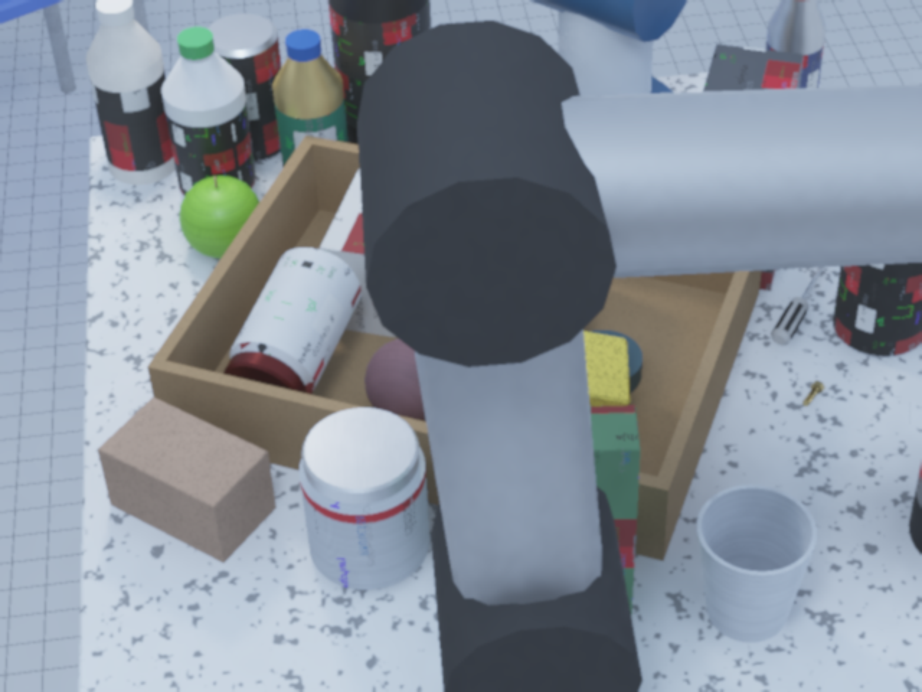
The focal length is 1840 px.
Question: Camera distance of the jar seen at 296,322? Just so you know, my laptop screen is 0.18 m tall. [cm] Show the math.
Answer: Physical size ≈ 6.8 cm
Opposite edges: (256, 303), (336, 343)
Size in the image = √((336 - 256)² + (343 - 303)²) = 89 px
Depth = focal length · physical size / size in the image = 1840 · 6.8 / 89 = 140.6 cm
